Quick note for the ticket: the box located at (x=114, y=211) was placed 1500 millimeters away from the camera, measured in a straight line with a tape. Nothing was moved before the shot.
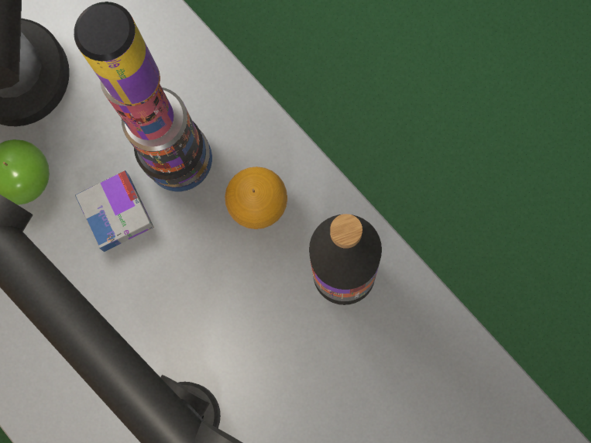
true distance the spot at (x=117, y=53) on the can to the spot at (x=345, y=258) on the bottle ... 376 millimeters
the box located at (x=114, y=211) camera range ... 1500 millimeters
